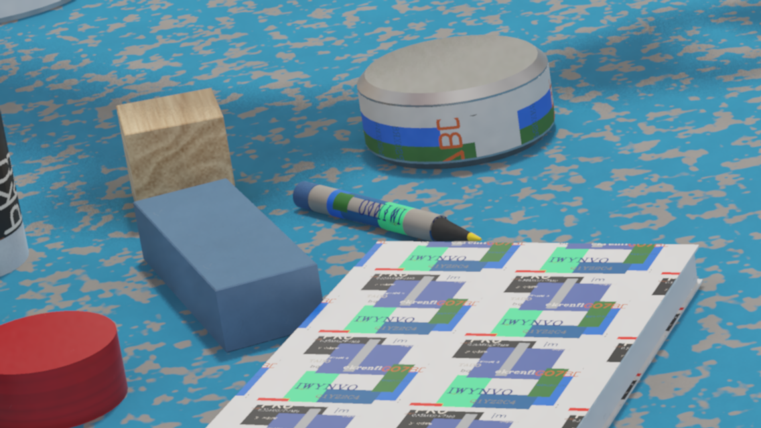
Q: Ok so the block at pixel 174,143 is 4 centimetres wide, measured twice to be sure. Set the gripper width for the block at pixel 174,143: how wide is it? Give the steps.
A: Real size = 4.0 cm (as stated)
So the width is 4.0 cm.
